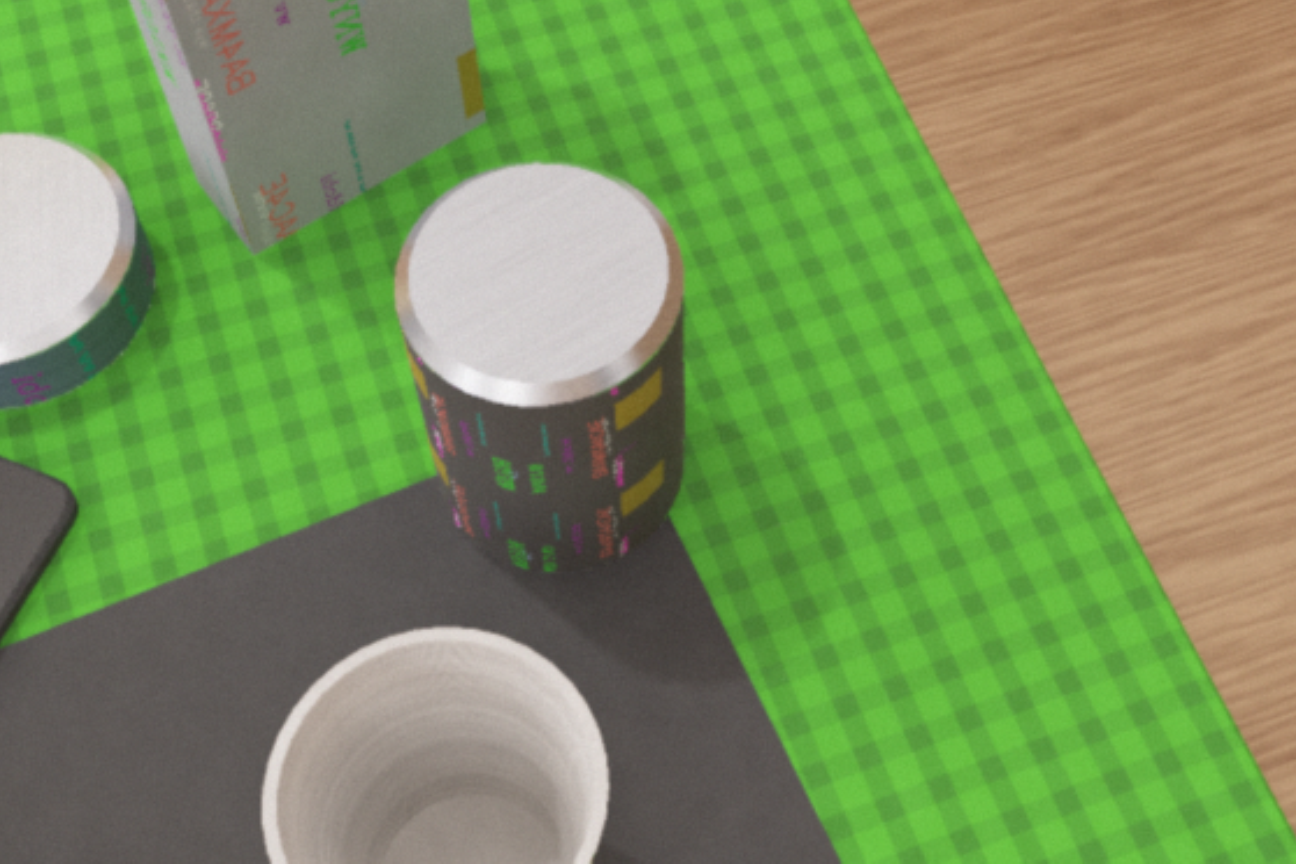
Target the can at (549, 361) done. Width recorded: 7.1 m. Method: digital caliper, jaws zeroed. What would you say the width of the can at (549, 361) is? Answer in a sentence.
I think there's been a mix-up: it looks like 7.1 centimetres, not 7.1 m.
